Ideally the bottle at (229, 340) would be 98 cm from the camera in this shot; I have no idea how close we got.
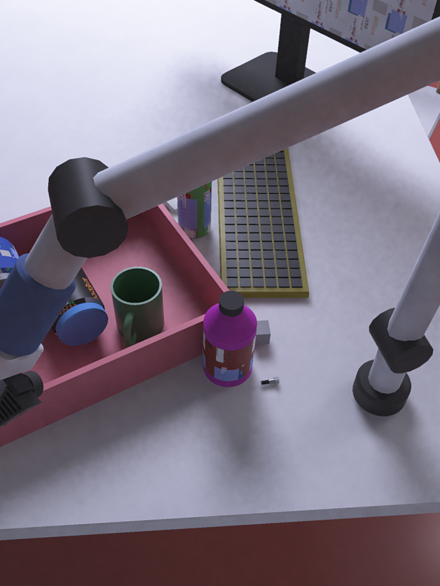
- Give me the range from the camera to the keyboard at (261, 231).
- about 102.3 cm
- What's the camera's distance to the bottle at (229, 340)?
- about 77.8 cm
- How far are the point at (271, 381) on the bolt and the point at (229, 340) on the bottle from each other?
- about 11 cm
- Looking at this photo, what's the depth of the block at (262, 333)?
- about 88.2 cm
